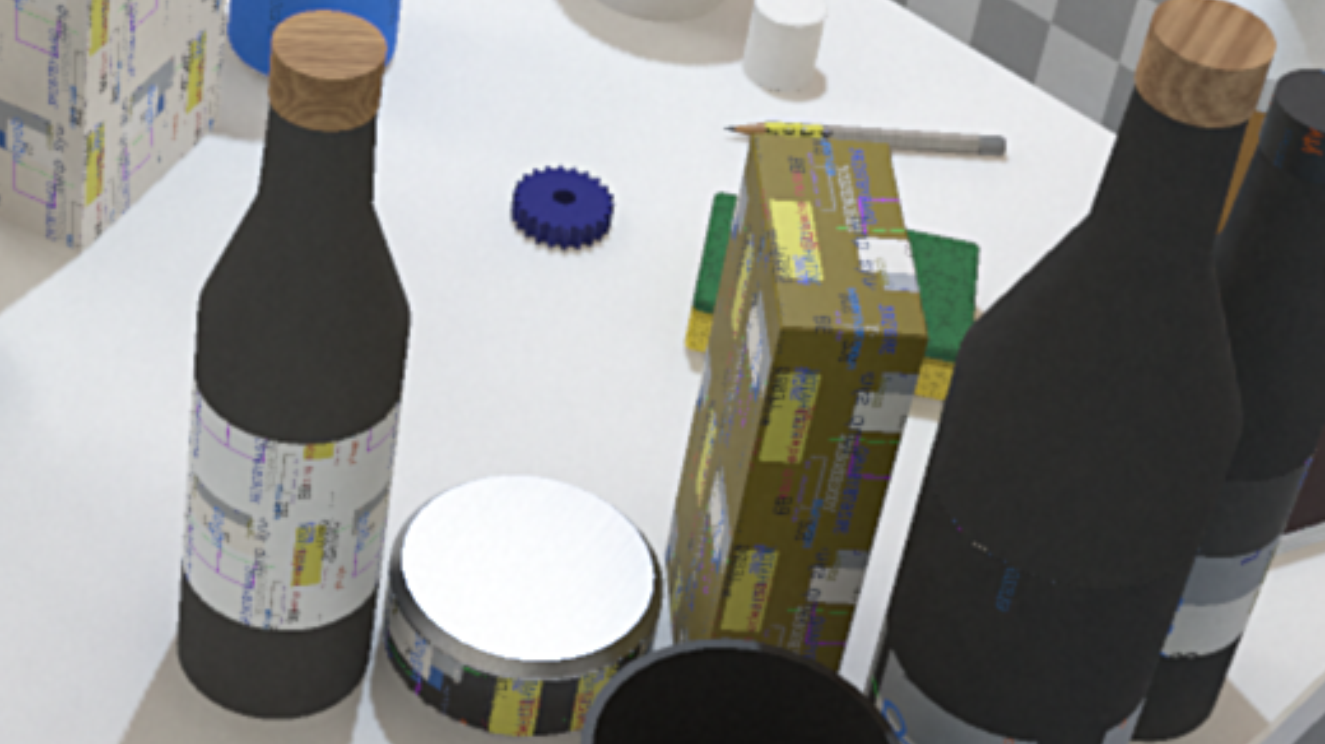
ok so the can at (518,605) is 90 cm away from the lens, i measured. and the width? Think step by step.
Distance: about 90.0 cm, as given
Endpoints: (385, 587), (655, 626)
Span in the image = sqrt((655 - 385)^2 + (626 - 587)^2) = 273 px
Focal length: about 2990 px
Real span = distance * span in the image / focal length = 90.0 * 273 / 2990 = 8.2 cm
